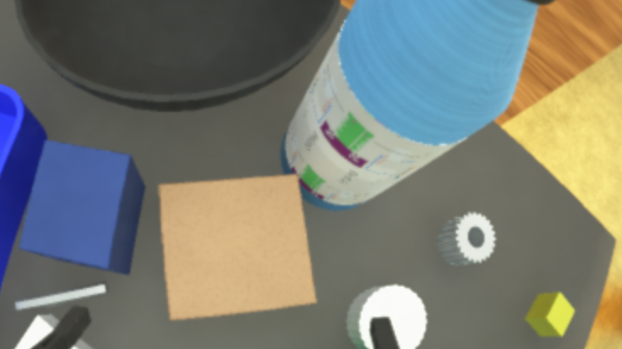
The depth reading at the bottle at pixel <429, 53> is 4.1 inches.
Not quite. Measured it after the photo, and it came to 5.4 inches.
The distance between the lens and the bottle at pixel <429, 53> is 5.4 inches.
